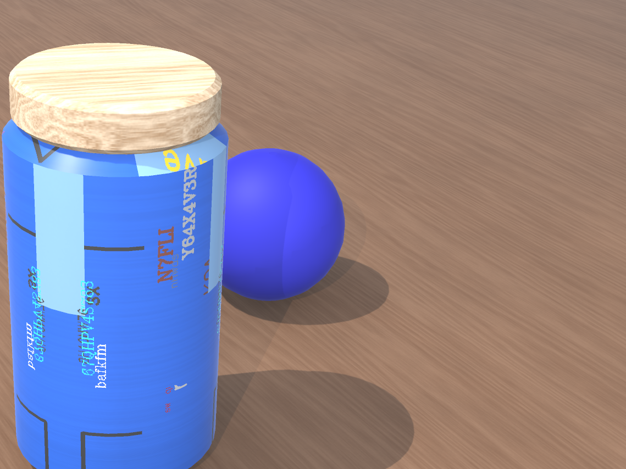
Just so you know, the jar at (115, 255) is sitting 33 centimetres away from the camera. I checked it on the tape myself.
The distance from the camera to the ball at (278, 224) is 46 centimetres.
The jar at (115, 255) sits 33 centimetres from the camera.
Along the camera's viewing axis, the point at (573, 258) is 56.2 centimetres out.
